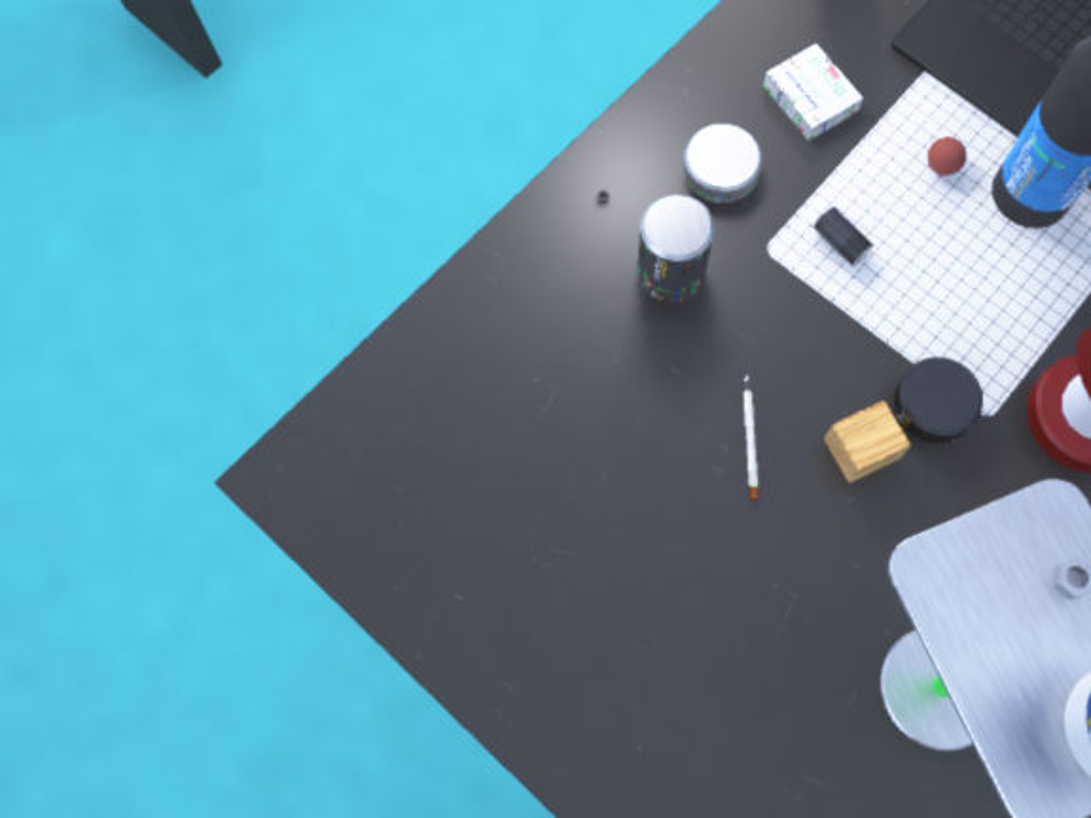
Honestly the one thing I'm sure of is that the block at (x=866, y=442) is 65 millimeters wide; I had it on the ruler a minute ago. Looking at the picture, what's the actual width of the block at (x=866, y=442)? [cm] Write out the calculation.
Real span ≈ 6.5 cm (your figure)
Answer: 6.5 cm
